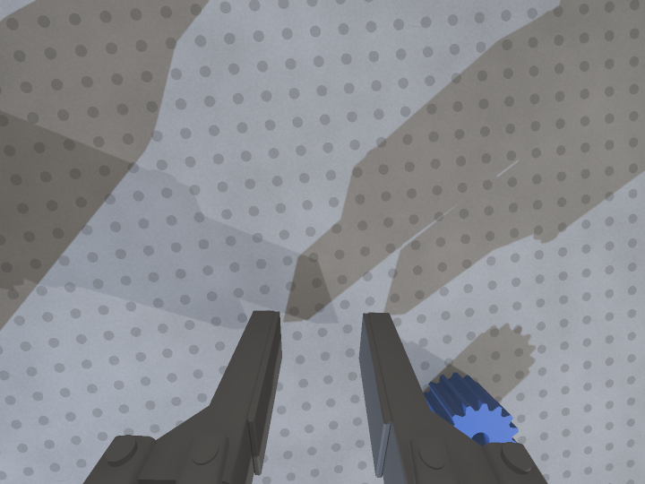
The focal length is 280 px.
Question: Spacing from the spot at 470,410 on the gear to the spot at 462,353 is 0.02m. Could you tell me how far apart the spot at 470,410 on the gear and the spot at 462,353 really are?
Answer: 0.02m

